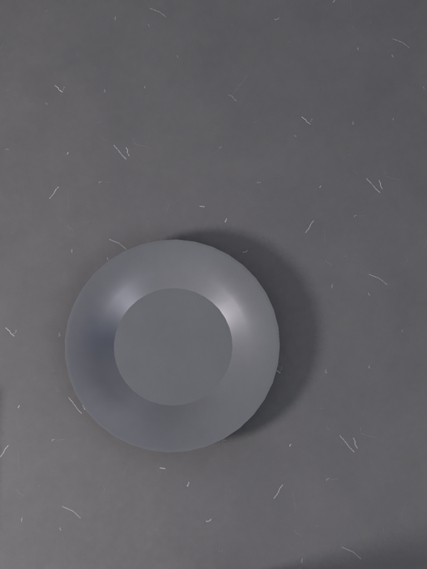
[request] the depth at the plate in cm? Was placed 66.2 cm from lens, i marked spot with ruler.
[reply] 66.2 cm.
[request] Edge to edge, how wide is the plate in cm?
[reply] Approximately 16.8 cm.
